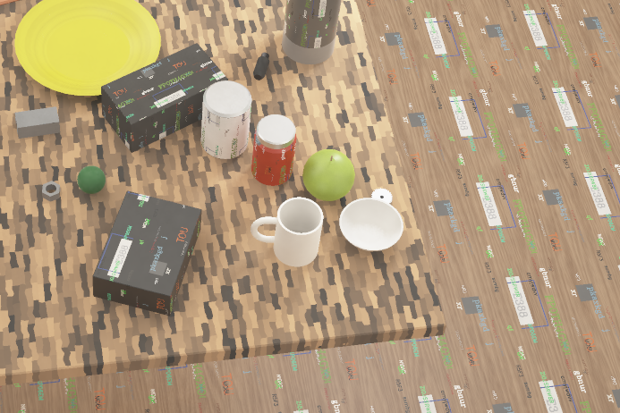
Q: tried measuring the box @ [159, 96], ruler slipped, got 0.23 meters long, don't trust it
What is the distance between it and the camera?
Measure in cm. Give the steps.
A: True size ≈ 19.2 cm
Edges: (109, 123), (219, 69)
Size in the image = √((219 − 109)² + (123 − 69)²) = 123 px
Focal length ≈ 1470 px
Depth = focal length × true size ÷ size in the image = 1470 × 19.2 ÷ 123 = 229.5 cm
